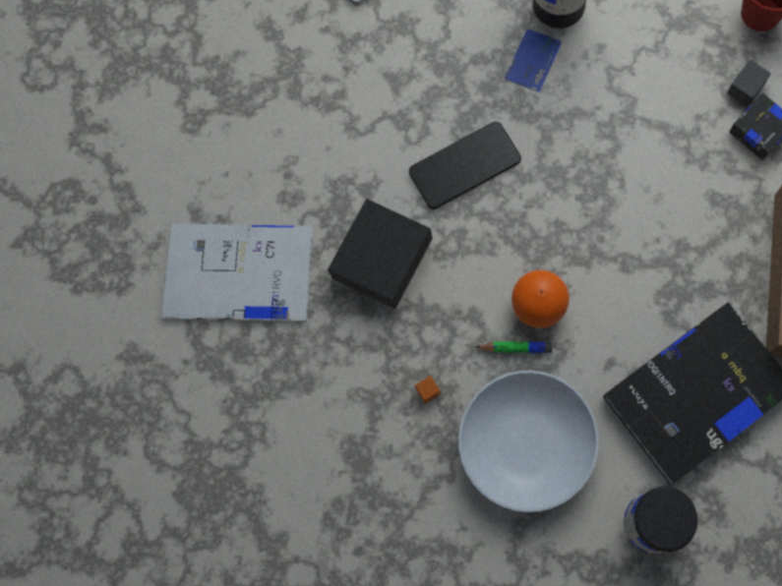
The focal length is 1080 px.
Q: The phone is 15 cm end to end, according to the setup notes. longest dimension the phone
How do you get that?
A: True size ≈ 15.0 cm (given)
No estimate is needed, so the answer is 15.0 cm.
